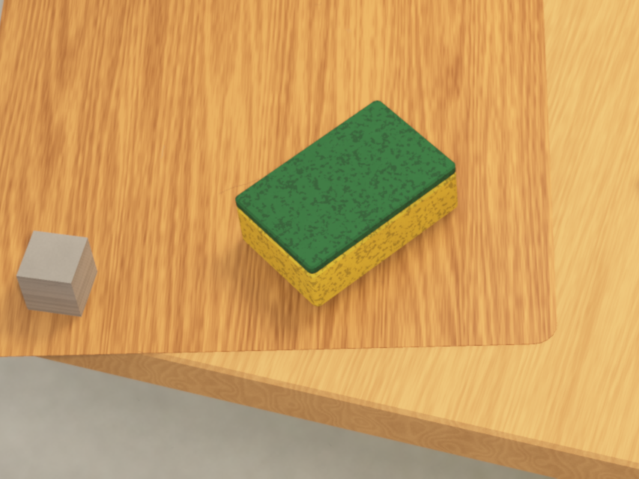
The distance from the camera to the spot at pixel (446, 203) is 106 centimeters.
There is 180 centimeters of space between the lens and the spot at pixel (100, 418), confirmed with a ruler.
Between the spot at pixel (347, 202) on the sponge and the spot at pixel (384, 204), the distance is 2 centimeters.
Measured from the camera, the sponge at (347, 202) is 101 centimeters away.
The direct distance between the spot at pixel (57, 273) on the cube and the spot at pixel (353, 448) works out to 78 centimeters.
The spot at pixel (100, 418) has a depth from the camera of 180 centimeters.
